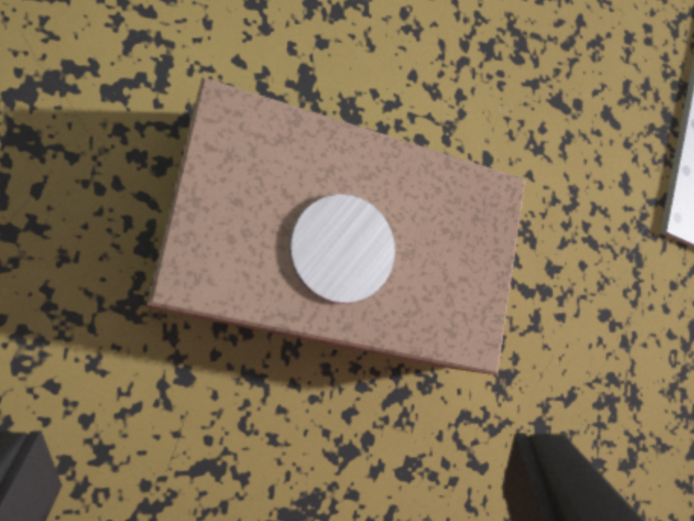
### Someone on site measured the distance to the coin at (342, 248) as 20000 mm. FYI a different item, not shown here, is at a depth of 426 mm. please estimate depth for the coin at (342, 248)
20000 mm can't be right. It looks like about 140 mm.

